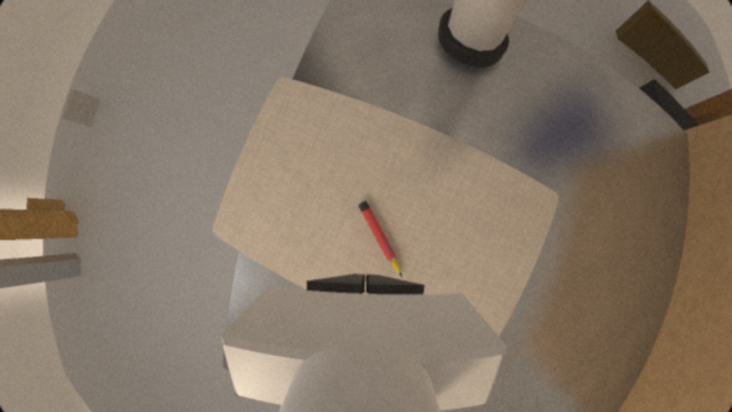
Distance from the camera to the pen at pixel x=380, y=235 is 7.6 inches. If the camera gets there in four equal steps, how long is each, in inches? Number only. 1.9
